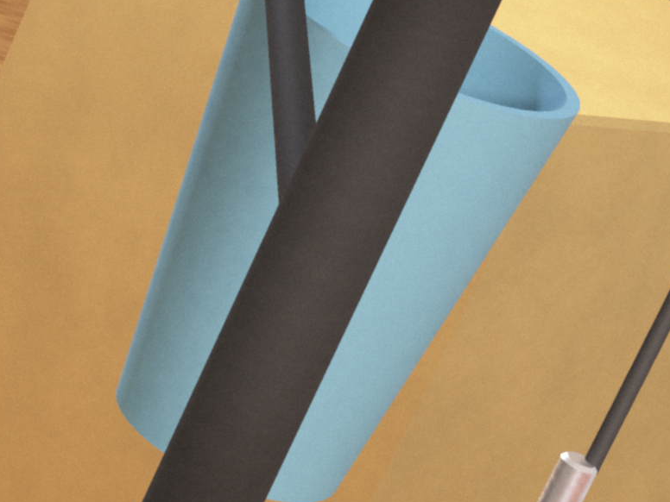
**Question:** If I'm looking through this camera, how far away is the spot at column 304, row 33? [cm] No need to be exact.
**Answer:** Measured from the camera, the spot at column 304, row 33 is 60 centimeters away.

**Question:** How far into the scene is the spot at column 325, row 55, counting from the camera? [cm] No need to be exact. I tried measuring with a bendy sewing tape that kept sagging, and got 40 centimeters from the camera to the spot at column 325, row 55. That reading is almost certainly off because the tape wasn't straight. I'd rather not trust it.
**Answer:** The range from the camera to the spot at column 325, row 55 is 63 centimeters.

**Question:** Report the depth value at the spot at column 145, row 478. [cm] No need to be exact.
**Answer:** The spot at column 145, row 478 has a depth from the camera of 178 centimeters.

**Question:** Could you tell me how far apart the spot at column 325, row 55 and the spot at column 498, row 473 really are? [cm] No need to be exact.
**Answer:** The segment joining the spot at column 325, row 55 and the spot at column 498, row 473 has a length of 114 centimeters.

